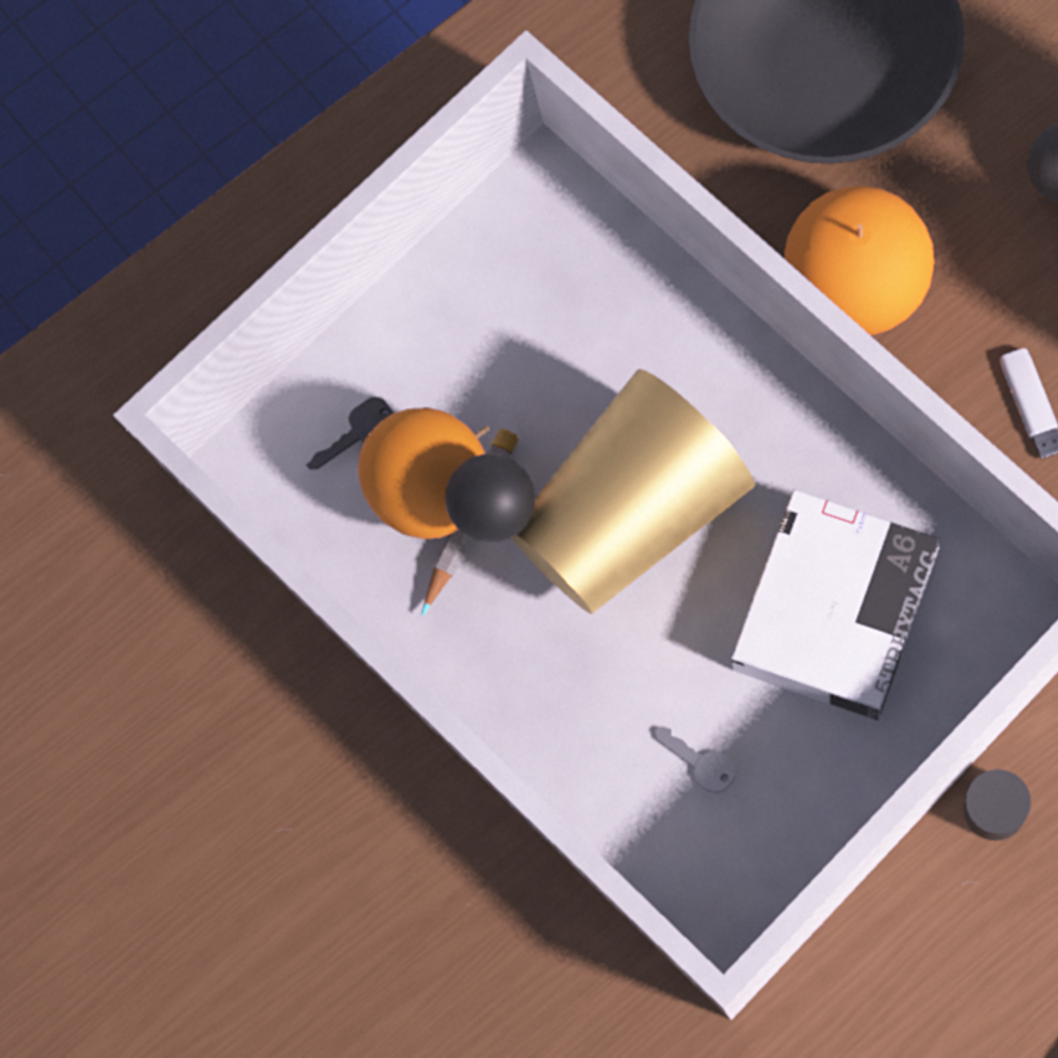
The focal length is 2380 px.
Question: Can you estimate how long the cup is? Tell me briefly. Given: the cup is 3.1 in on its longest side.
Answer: It's 3.1 in long.

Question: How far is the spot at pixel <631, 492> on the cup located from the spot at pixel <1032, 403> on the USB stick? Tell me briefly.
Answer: 6.4 in

